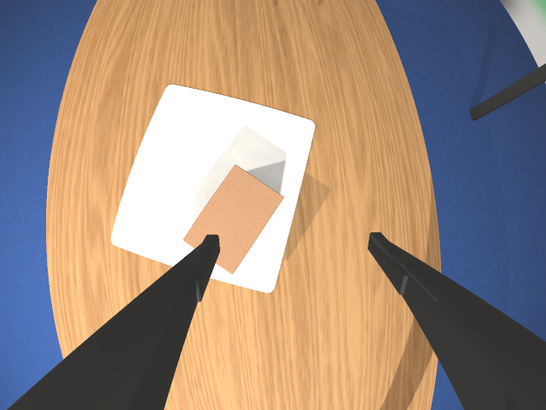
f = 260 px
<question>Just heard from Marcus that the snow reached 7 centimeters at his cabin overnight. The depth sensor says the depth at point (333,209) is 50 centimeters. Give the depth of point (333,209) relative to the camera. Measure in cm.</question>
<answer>50</answer>
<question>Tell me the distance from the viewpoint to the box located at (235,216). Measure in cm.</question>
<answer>40.9</answer>
